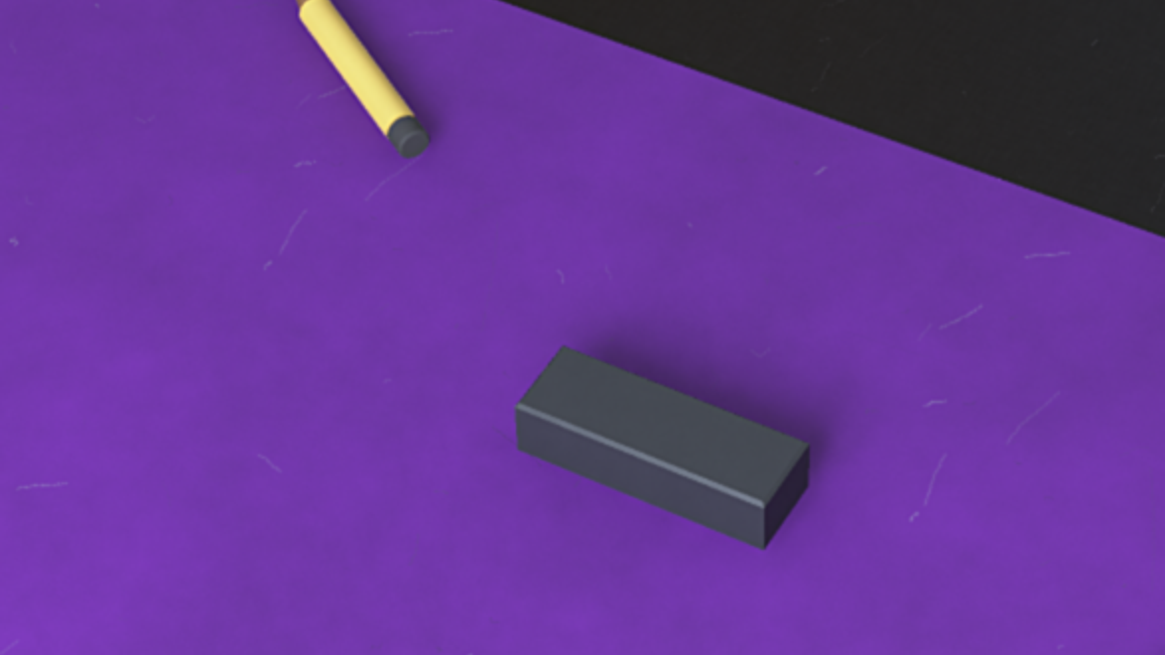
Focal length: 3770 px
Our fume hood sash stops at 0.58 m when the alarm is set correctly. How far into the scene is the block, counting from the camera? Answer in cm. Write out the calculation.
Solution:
True span ~ 4.2 cm
Endpoints: (640, 498), (682, 393)
Span in pixels = sqrt((682 - 640)**2 + (498 - 393)**2) = 113 px
Depth = focal length * true span / span in pixels = 3770 * 4.2 / 113 = 140.1 cm
